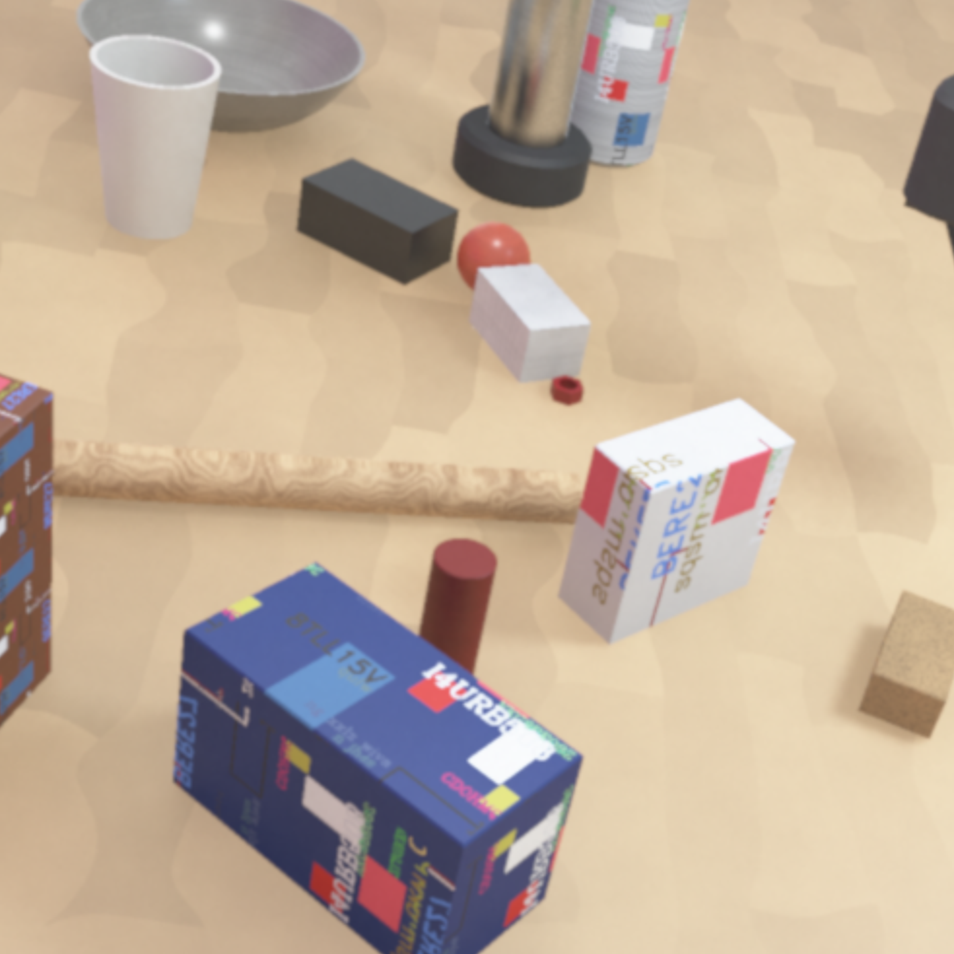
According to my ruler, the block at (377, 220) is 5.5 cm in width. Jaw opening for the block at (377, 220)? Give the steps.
Actual size ≈ 5.5 cm (your figure)
Answer: 5.5 cm
